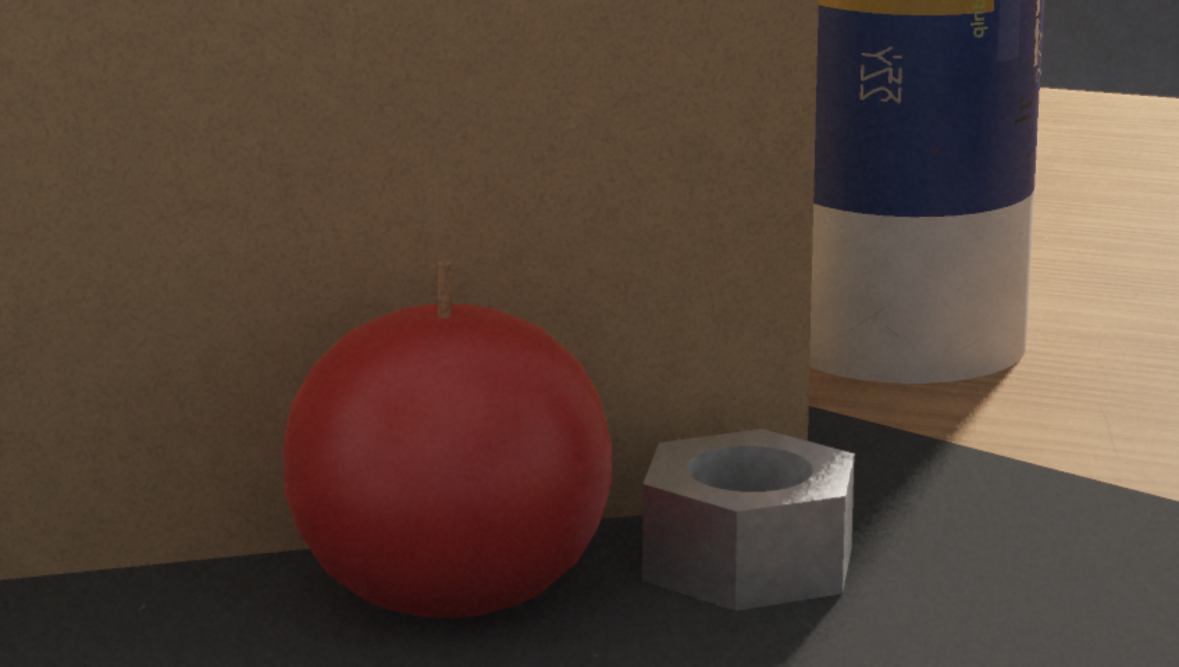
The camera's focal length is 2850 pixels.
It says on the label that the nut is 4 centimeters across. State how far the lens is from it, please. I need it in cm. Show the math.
Physical size = 4.0 cm (as stated)
Endpoints: (643, 520), (851, 520)
Size in pixels = 851 - 643 = 208 px
Distance = focal length × physical size / size in pixels = 2850 × 4.0 / 208 = 54.8 cm
